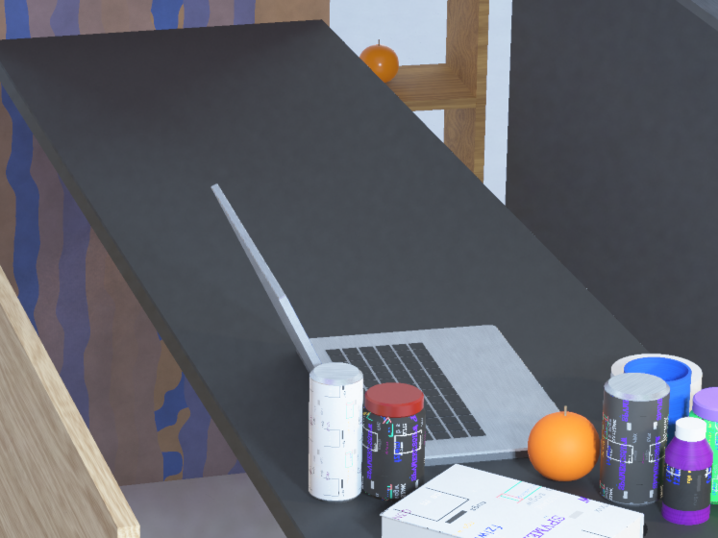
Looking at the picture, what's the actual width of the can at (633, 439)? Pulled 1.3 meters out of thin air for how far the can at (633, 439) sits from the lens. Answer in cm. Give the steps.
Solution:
Distance ≈ 320.0 cm
Endpoints: (602, 437), (666, 441)
Span in pixels = sqrt((666 - 602)^2 + (441 - 437)^2) = 64 px
Focal length ≈ 3200 px
Physical span = distance * span in pixels / focal length = 320.0 * 64 / 3200 = 6.4 cm
